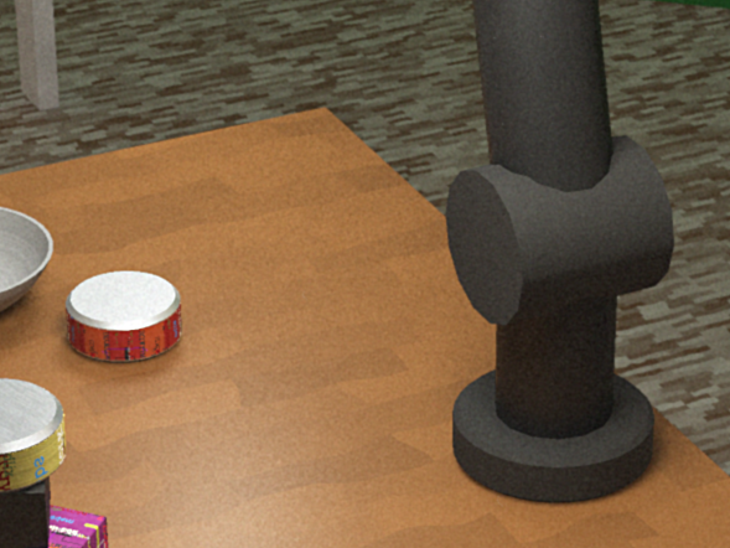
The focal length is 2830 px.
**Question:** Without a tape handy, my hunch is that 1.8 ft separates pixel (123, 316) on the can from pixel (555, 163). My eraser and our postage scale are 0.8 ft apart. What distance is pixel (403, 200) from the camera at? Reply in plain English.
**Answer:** Maybe 7.6 ft.

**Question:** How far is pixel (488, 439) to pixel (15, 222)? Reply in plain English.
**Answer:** roughly 1.6 ft

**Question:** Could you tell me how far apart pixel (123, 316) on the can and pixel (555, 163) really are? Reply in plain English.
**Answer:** About 1.3 ft apart.

